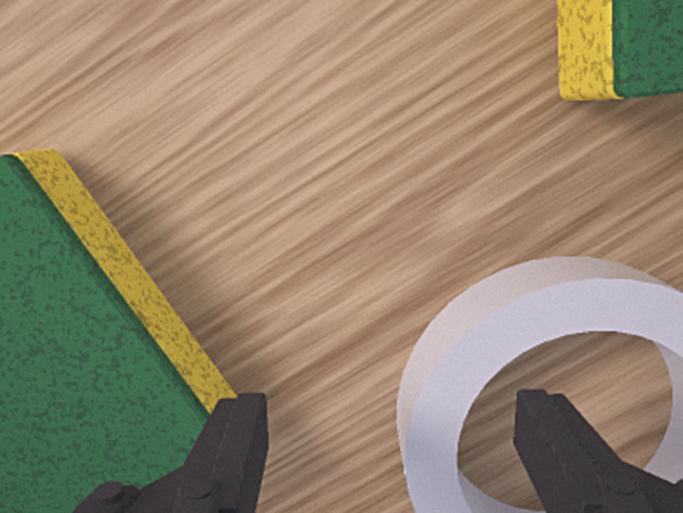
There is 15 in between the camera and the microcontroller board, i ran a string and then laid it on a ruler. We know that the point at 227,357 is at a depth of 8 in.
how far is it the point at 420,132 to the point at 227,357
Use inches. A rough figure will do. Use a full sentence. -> Taking depth into account, the point at 420,132 and the point at 227,357 are 4 in apart.
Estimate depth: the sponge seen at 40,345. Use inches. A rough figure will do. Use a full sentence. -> The camera sees the sponge seen at 40,345 at a depth of 7 in.
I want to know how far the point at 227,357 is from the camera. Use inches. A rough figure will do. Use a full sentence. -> The depth of the point at 227,357 is 8 in.
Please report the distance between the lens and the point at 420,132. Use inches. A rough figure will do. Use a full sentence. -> The z-distance from the camera to the point at 420,132 is 7 in.
